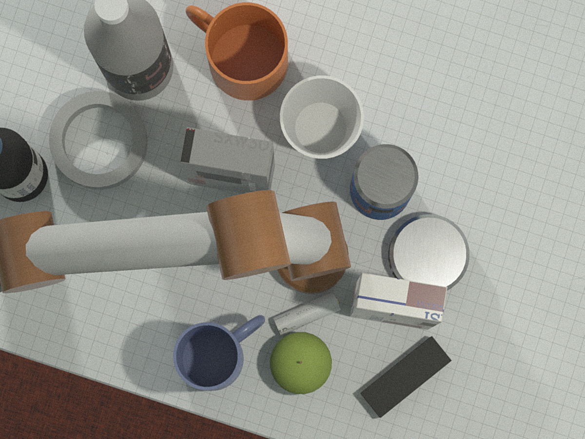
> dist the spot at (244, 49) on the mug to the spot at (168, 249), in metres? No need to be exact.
Roughly 0.5 metres.
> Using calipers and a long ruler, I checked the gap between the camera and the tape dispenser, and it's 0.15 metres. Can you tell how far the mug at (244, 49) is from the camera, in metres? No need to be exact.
Roughly 1.9 metres.
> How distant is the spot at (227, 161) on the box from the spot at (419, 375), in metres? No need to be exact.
Roughly 0.3 metres.
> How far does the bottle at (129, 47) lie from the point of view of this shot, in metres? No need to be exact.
Roughly 1.7 metres.
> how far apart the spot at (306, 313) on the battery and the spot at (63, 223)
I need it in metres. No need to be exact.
Roughly 0.3 metres.
